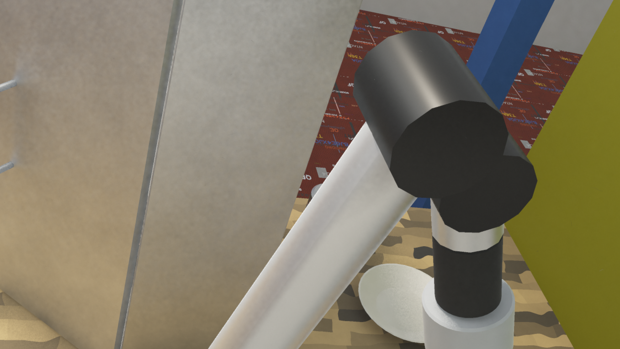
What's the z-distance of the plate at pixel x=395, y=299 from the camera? 48.2 inches
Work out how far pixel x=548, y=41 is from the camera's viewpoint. 177 inches
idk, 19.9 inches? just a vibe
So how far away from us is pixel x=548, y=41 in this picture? 177 inches
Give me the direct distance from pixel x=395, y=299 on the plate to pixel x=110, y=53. 27.2 inches
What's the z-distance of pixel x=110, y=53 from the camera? 28.4 inches
